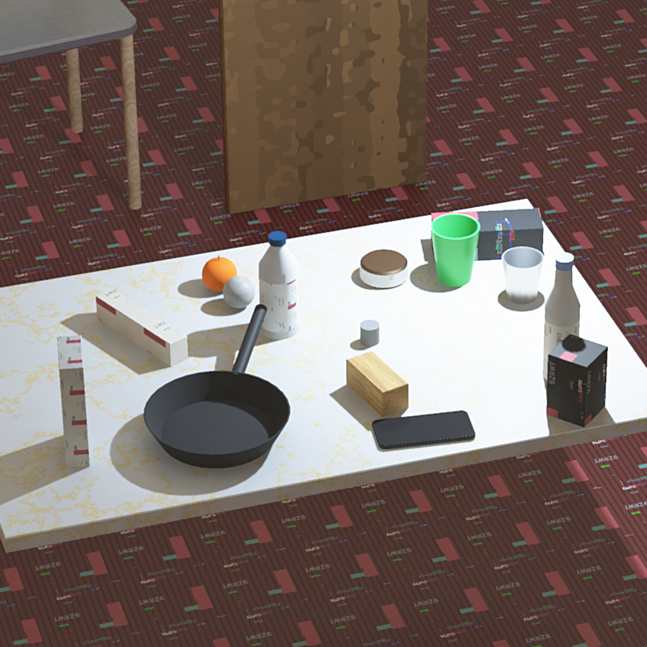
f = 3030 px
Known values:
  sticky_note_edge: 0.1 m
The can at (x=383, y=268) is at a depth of 5.3 m.
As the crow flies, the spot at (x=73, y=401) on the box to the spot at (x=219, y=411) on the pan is 0.3 m.
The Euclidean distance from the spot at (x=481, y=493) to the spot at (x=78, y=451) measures 1.2 m.
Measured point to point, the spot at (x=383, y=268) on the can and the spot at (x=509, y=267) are 0.2 m apart.
